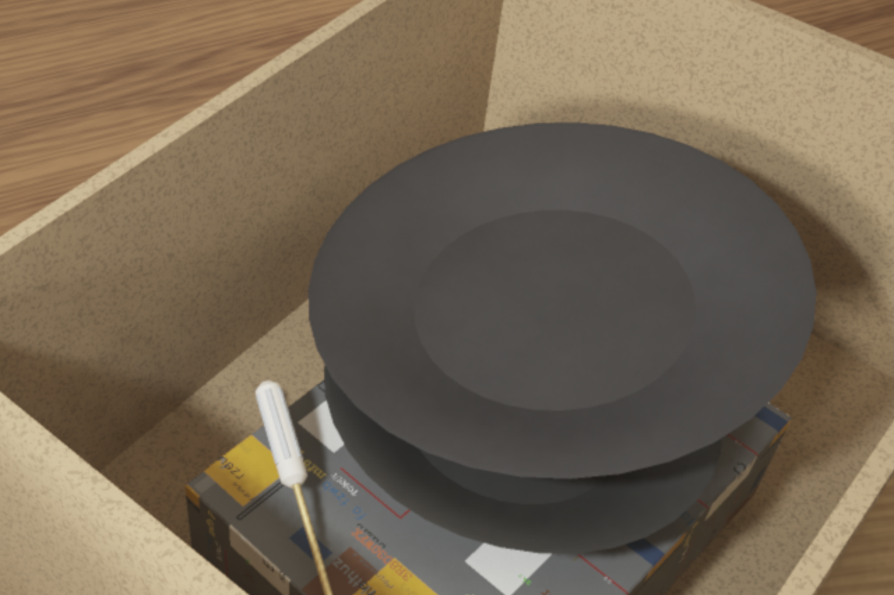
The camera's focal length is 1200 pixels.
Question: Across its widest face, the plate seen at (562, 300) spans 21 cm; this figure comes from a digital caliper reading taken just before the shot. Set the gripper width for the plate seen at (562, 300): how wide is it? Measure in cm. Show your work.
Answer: Physical size ≈ 21.0 cm (given)
No estimate is needed, so the answer is 21.0 cm.
